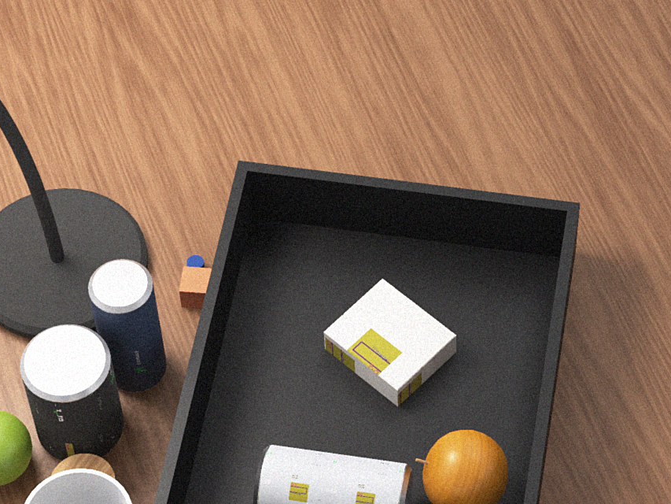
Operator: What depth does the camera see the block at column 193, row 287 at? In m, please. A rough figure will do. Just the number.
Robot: 2.1
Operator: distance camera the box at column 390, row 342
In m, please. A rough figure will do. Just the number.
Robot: 2
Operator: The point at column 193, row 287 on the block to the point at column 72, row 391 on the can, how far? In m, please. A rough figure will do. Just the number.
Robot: 0.2
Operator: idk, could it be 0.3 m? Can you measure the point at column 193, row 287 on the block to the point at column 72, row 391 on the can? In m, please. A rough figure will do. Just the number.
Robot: 0.2
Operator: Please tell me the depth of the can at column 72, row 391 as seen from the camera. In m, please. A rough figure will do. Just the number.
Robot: 1.9
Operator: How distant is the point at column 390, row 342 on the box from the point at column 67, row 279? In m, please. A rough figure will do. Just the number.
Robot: 0.3
